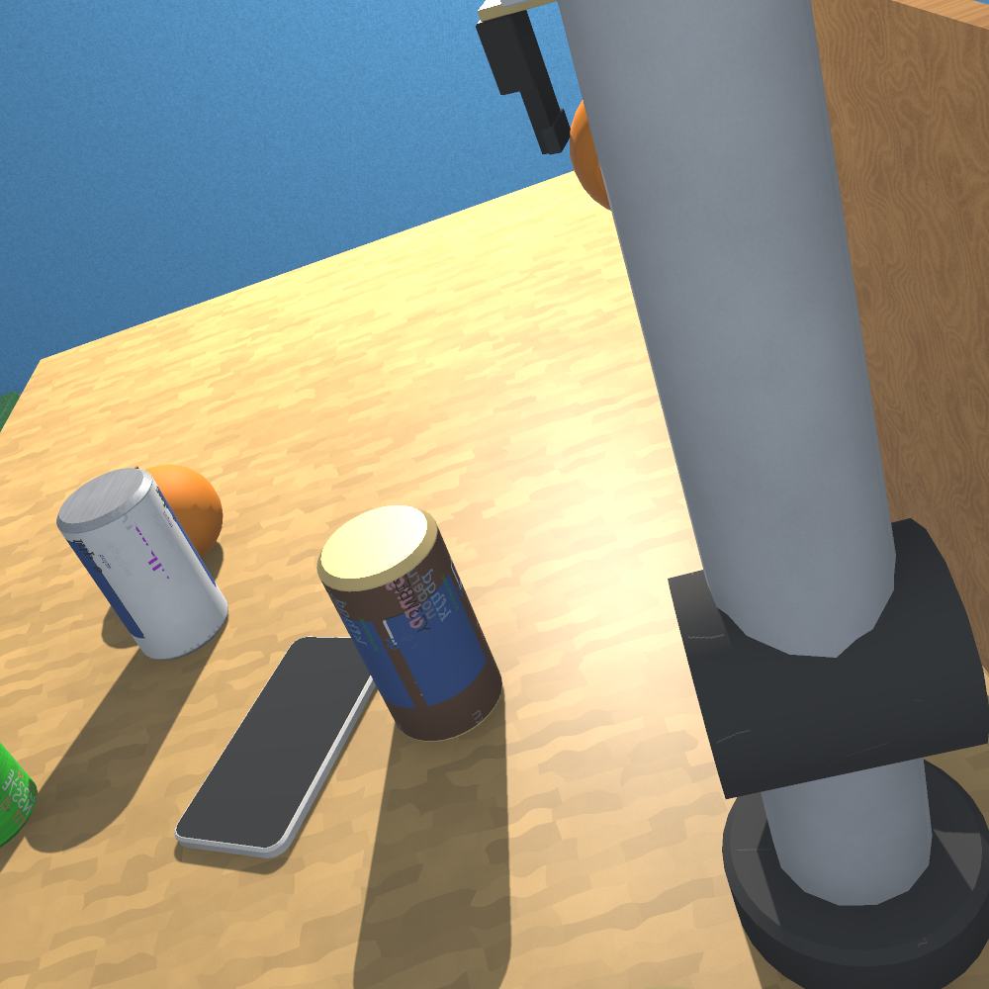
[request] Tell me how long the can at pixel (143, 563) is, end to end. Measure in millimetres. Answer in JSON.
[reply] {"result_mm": 132}
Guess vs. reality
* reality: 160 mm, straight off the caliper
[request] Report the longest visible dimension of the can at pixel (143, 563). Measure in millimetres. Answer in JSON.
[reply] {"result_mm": 160}
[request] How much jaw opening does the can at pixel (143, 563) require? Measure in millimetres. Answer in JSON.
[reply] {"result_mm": 77}
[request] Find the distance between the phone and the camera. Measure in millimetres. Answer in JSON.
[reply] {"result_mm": 725}
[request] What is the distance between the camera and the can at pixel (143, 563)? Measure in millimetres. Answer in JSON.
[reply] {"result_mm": 812}
